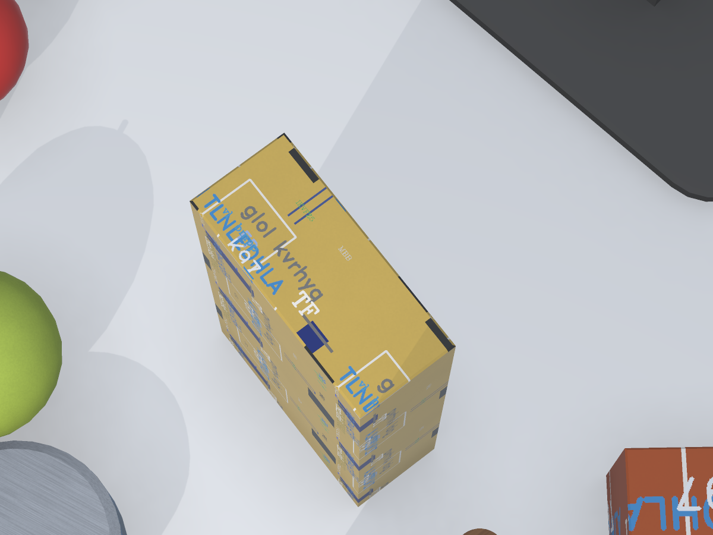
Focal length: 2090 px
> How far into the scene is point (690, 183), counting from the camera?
Approximately 34.5 in
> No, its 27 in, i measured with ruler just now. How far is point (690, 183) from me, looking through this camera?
27 in
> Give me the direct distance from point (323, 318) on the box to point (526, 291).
Approximately 6.4 in
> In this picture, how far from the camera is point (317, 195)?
Approximately 21.4 in
